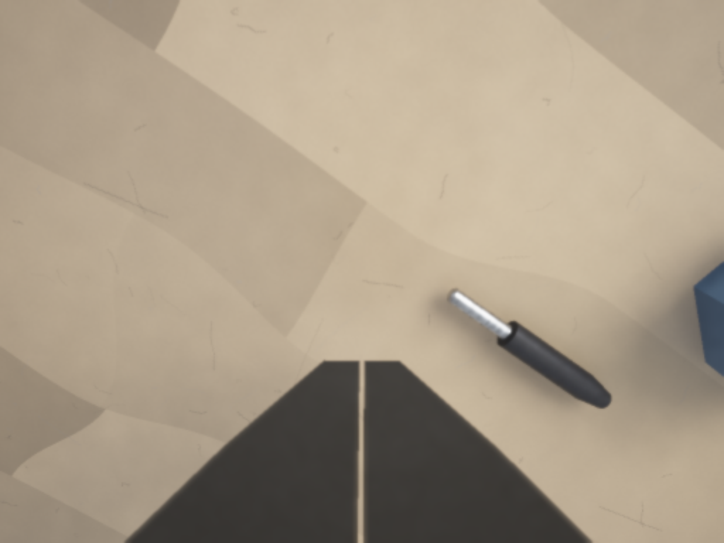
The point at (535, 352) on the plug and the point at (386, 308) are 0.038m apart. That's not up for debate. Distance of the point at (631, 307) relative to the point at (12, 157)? Straight line: 0.157m.
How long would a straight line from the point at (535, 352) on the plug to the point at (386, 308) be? I get 0.038m.
